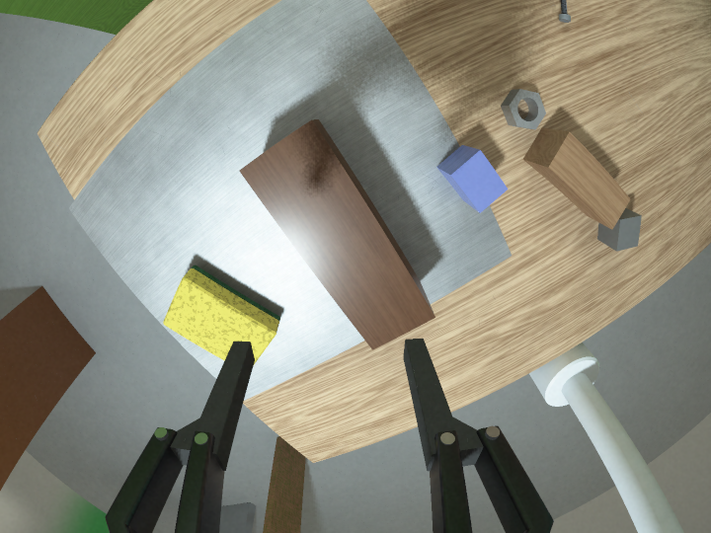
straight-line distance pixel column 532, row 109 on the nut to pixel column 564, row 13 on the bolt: 10 centimeters
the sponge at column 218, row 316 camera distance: 29 centimeters
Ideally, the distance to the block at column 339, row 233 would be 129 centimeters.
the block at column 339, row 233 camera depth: 23 centimeters
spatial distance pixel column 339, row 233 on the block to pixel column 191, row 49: 20 centimeters
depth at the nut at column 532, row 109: 24 centimeters
